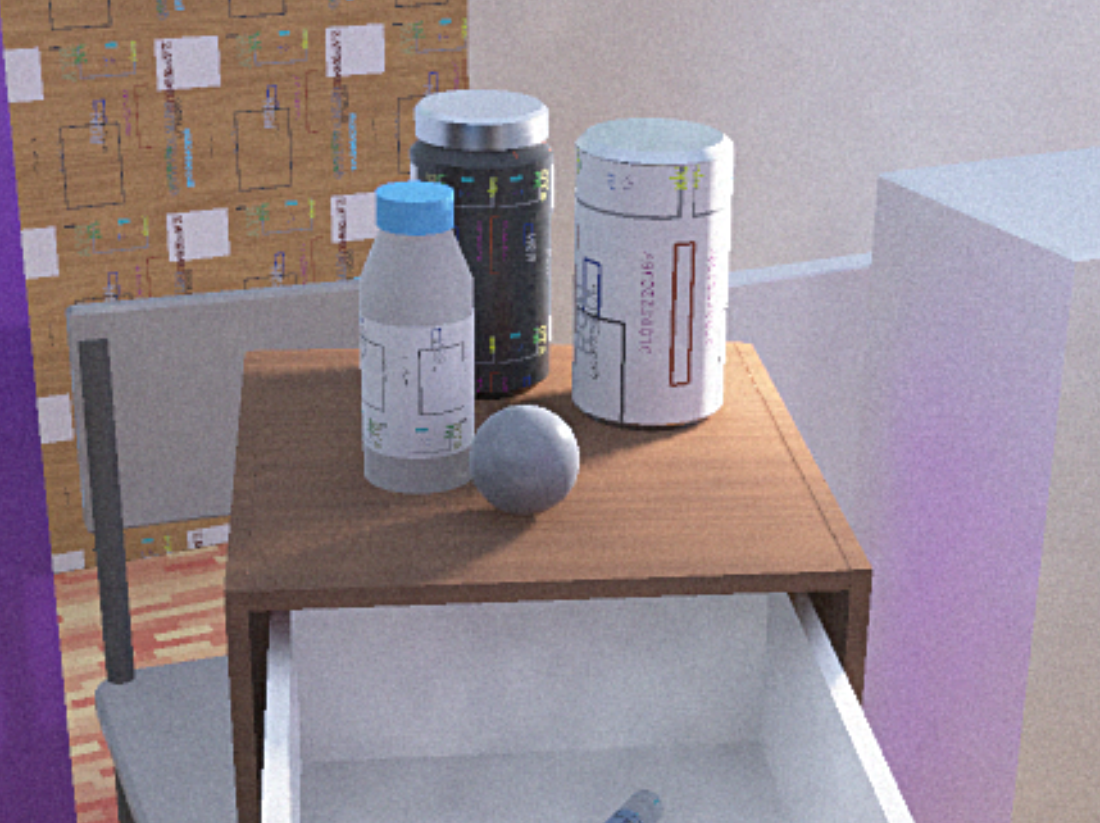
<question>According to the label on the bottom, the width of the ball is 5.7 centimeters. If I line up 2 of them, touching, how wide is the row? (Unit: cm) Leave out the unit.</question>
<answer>11.4</answer>
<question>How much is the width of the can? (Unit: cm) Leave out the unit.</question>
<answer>8.9</answer>
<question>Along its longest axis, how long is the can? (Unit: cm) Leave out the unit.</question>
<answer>18.2</answer>
